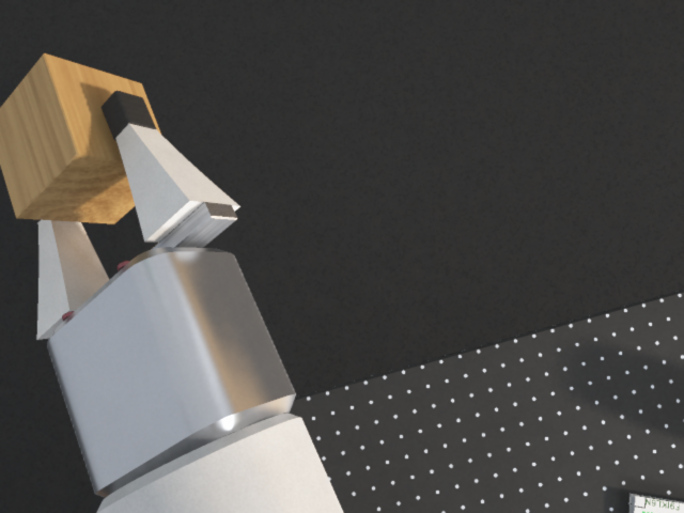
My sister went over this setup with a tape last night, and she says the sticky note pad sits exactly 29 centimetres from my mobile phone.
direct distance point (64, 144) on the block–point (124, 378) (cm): 8.1
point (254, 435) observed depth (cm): 16.5
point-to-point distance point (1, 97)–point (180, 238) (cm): 133.4
